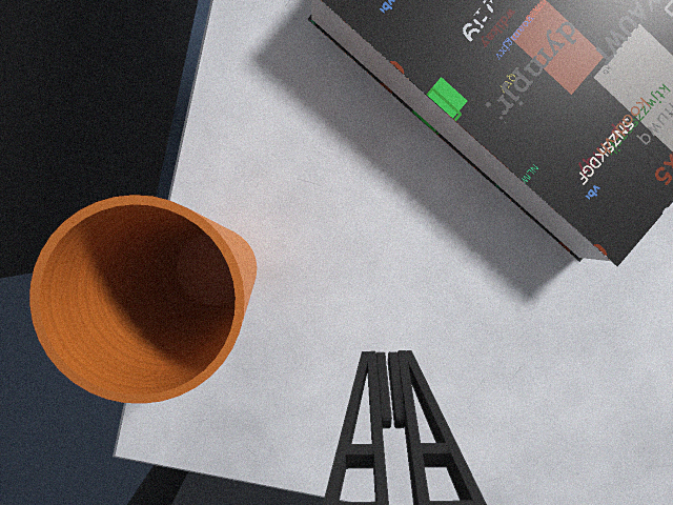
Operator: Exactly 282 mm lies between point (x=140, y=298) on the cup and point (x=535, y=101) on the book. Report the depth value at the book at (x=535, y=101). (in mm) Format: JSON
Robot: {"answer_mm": 293}
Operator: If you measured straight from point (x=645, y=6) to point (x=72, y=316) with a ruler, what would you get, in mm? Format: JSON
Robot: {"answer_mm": 389}
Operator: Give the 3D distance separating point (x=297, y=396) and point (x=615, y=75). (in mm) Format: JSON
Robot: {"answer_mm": 319}
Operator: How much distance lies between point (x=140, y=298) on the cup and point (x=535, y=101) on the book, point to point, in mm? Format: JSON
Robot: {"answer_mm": 282}
